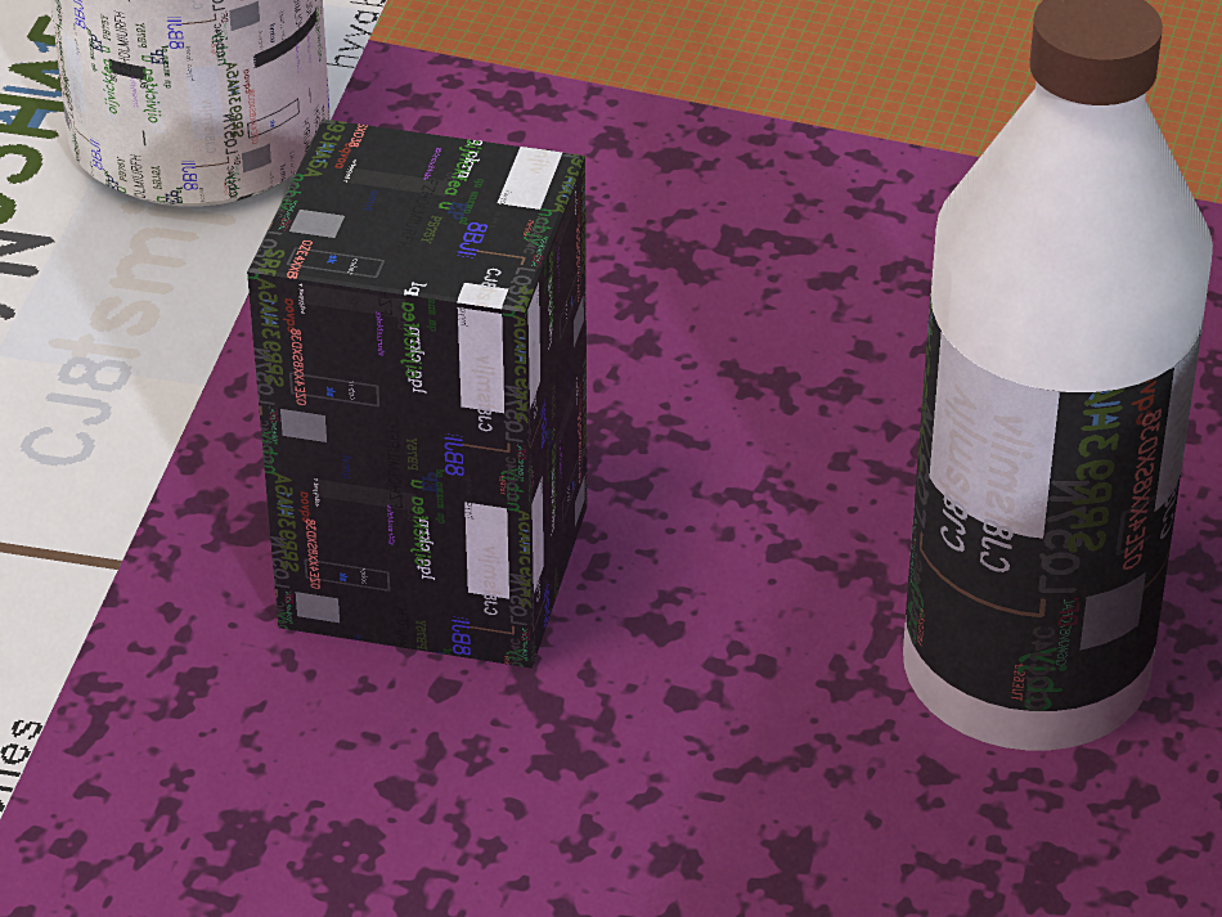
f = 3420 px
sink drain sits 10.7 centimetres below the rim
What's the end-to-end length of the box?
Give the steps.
Distance ≈ 90.8 cm
Endpoints: (415, 132), (418, 649)
Apparent span = sqrt((418 - 415)^2 + (649 - 132)^2) = 517 px
Physical span = distance * apparent span / focal length = 90.8 * 517 / 3420 = 13.7 cm
